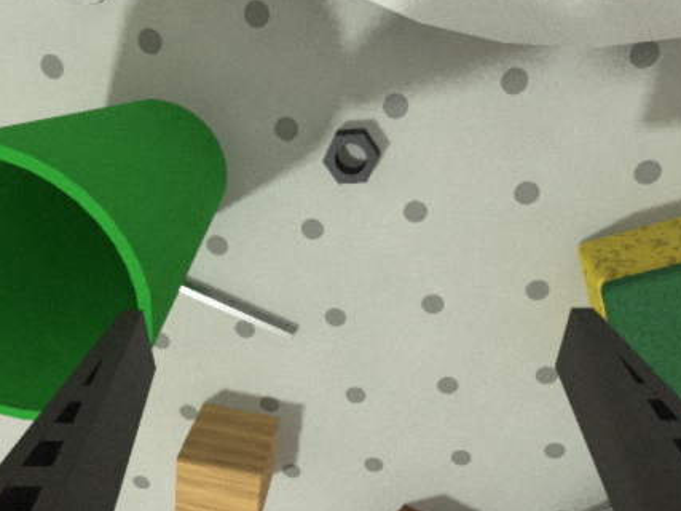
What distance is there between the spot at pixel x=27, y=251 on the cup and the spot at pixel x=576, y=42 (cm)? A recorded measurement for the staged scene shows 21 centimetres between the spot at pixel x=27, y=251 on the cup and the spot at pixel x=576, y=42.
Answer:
21 centimetres
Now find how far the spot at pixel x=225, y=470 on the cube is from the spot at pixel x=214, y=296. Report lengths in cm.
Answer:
about 8.3 centimetres
